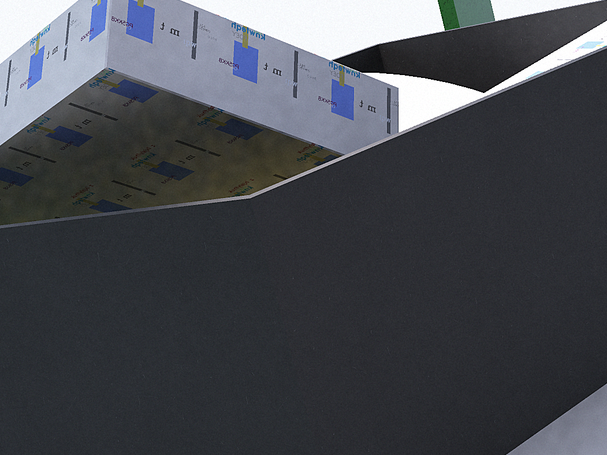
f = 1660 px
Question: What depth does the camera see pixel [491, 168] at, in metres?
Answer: 0.83 m

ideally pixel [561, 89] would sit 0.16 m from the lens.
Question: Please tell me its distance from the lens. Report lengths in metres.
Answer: 0.88 m

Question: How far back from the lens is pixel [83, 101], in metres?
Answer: 0.84 m

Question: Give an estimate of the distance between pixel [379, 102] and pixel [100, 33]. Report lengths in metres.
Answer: 0.17 m

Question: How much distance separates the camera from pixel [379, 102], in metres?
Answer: 0.91 m

